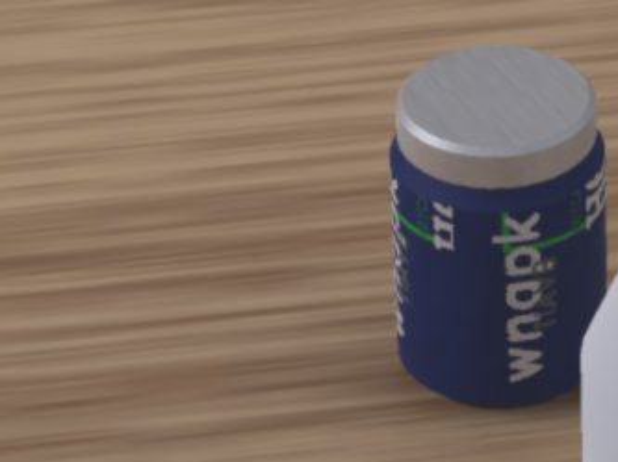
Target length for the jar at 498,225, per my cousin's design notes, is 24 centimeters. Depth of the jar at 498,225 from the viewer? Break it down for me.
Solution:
Real size: about 11.1 cm
Edge pixels: (498, 47), (498, 409)
Apparent size = 409 - 47 = 362 px
Focal length: about 4620 px
Depth = focal length * real size / apparent size = 4620 * 11.1 / 362 = 141.7 cm
